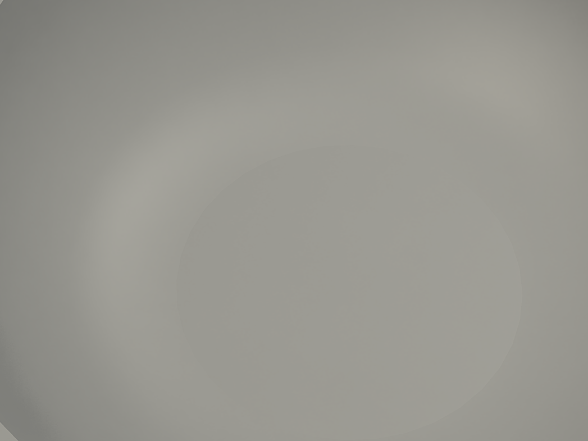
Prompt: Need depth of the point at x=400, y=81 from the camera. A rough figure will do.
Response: 59 cm

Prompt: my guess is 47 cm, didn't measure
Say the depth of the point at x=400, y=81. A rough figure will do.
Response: 59 cm

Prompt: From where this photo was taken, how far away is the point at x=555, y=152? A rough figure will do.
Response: 57 cm

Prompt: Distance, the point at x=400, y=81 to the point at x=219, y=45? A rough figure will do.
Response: 4 cm

